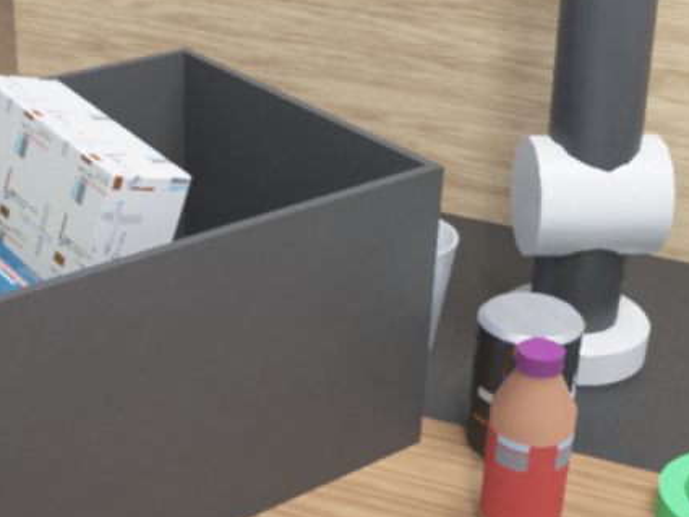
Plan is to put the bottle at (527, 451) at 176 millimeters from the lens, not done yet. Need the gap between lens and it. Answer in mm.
914 millimeters.
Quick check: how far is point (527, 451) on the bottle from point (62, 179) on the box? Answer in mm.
342 millimeters.
